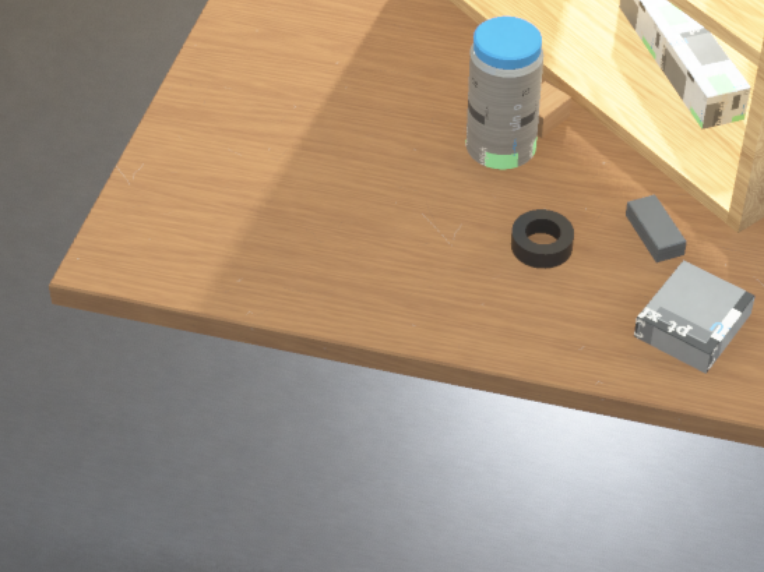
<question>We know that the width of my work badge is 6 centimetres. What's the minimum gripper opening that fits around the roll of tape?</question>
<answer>Just about 5 centimetres.</answer>
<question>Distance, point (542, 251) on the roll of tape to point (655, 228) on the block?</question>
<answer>Roughly 11 centimetres.</answer>
